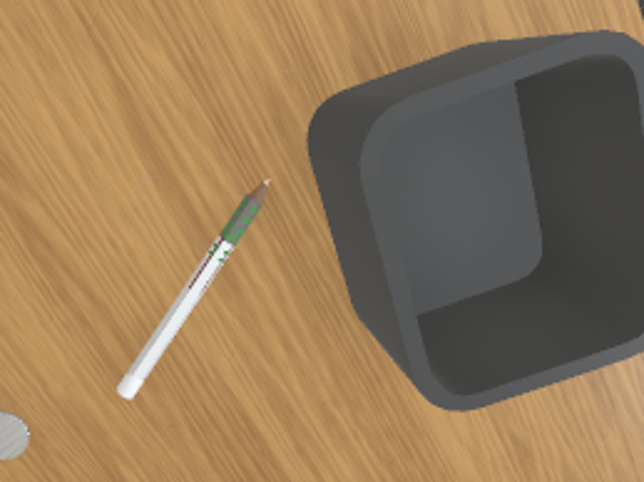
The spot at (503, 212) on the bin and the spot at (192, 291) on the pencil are 0.14 m apart.
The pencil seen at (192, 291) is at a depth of 0.28 m.
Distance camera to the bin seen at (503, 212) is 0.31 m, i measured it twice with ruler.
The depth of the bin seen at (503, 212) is 0.31 m.
